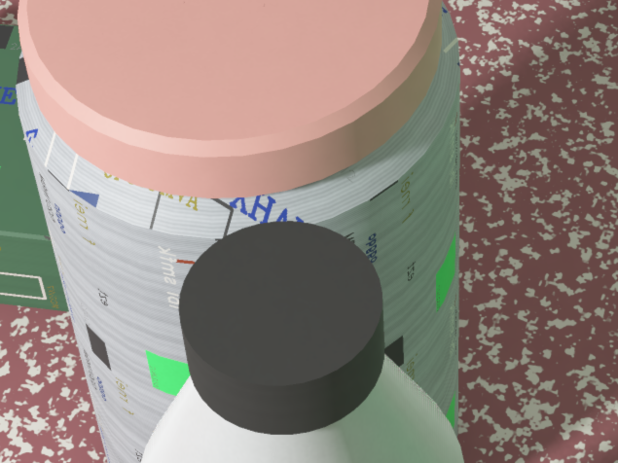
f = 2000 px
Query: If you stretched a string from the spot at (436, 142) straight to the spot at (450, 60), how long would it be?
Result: The direct distance between the spot at (436, 142) and the spot at (450, 60) works out to 1.7cm.
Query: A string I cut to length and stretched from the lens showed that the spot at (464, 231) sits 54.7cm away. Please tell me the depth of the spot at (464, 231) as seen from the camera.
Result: Measured from the camera, the spot at (464, 231) is 54.7cm away.
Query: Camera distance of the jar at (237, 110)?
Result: The distance from the camera to the jar at (237, 110) is 36.4cm.
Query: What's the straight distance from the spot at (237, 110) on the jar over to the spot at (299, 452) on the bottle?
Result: A straight line from the spot at (237, 110) on the jar to the spot at (299, 452) on the bottle would be 7.3cm long.
